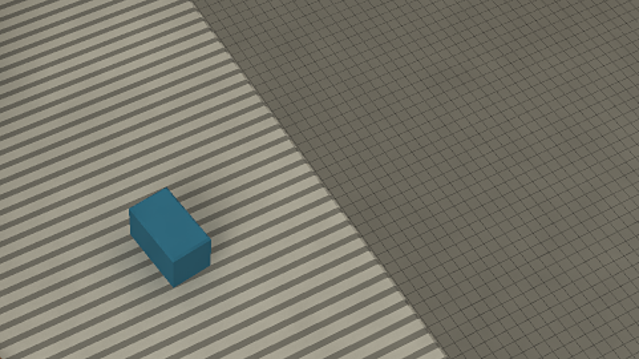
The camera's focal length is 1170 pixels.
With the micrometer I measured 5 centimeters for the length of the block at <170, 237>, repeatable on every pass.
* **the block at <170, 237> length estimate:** 5 centimeters
